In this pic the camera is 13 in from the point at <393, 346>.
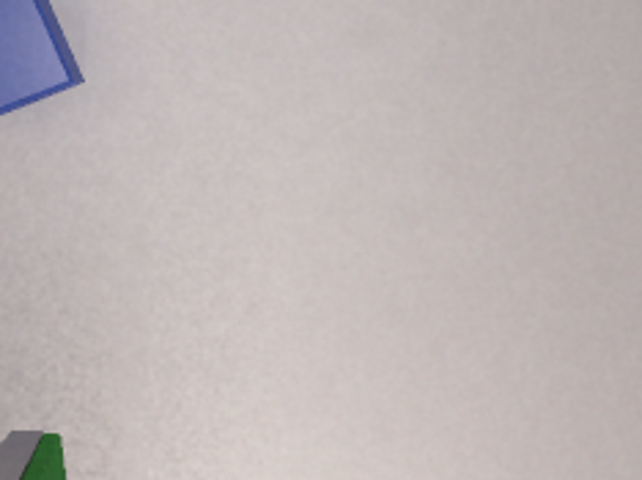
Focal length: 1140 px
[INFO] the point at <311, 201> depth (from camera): 12.7 in
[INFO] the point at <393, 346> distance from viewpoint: 13 in
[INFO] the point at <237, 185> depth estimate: 12.5 in
